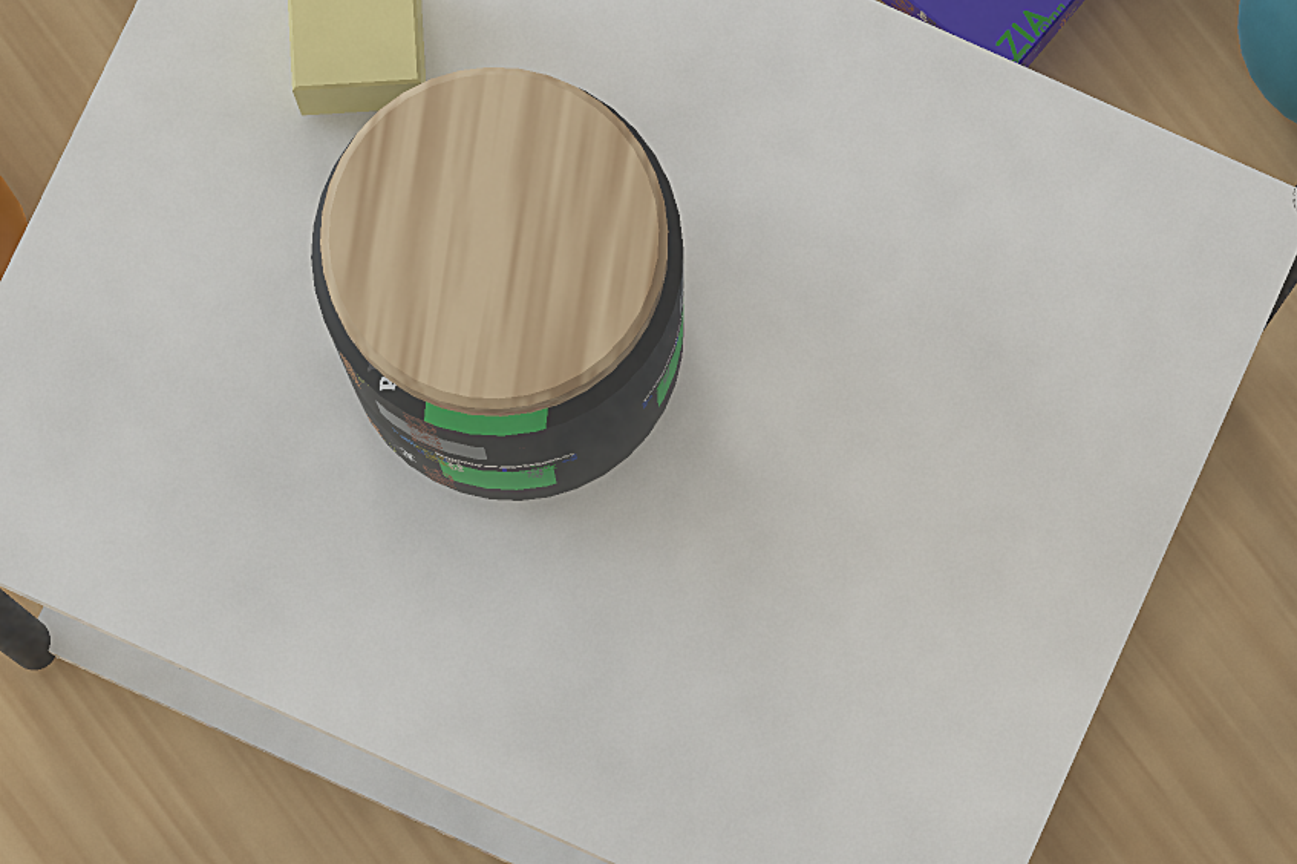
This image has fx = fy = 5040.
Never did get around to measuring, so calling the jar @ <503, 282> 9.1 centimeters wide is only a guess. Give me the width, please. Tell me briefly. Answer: About 8.2 centimeters.
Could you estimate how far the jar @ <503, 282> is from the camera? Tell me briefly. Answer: Close to 110.5 centimeters.
